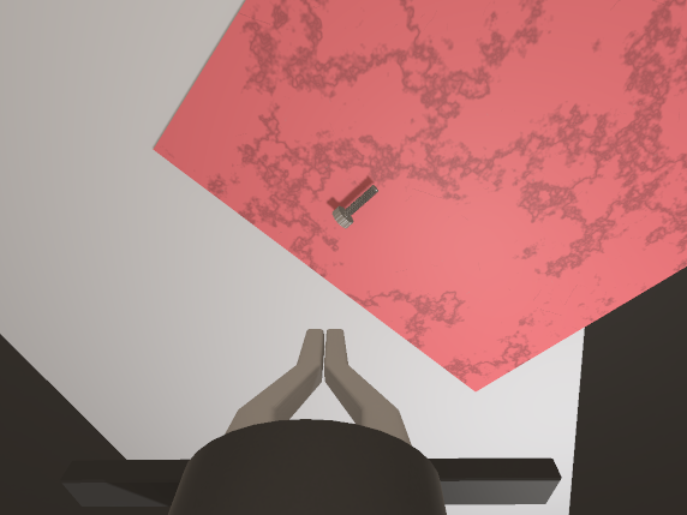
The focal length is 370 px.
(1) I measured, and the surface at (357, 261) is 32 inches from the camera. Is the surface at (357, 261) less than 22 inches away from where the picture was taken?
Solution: No
